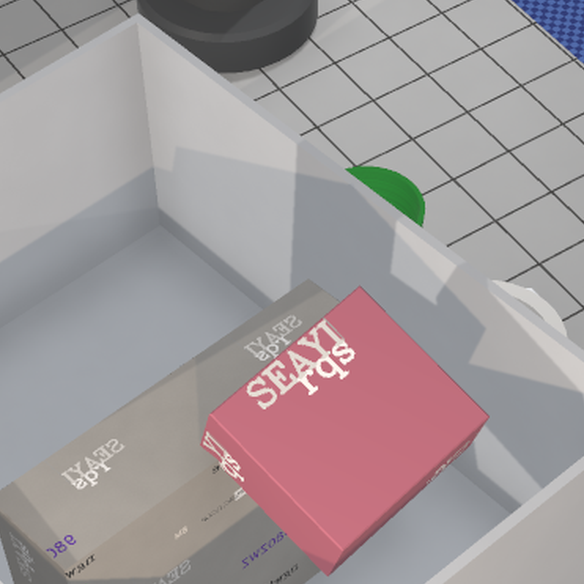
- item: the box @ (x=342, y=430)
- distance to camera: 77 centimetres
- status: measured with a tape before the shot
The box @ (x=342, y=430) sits 77 centimetres from the camera.
